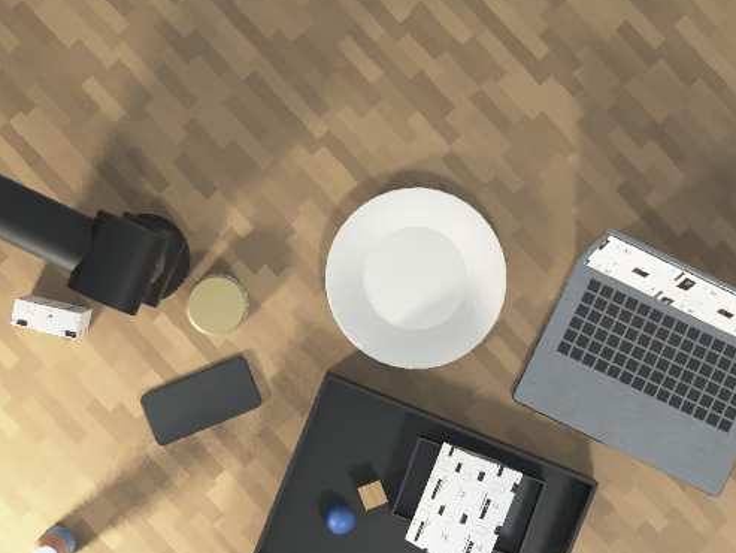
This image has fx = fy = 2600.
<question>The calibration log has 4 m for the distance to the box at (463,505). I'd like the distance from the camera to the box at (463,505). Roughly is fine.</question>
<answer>4 m</answer>
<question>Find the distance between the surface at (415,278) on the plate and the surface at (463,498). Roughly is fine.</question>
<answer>Approx. 0.4 m</answer>
